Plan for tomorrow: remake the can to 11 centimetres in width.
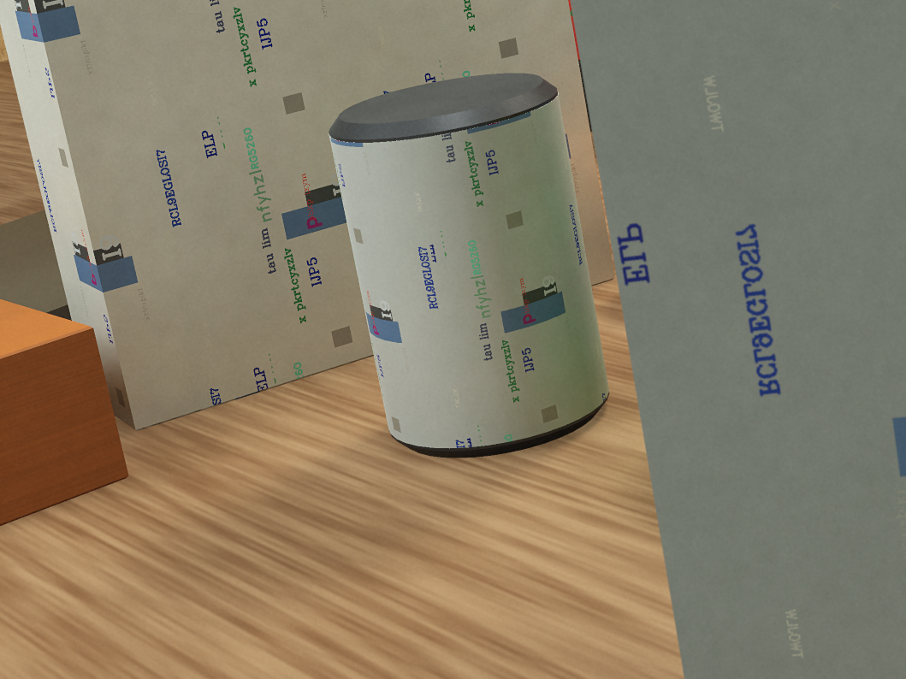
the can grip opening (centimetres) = 7.2
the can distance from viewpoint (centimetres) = 63.7
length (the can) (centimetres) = 12.4
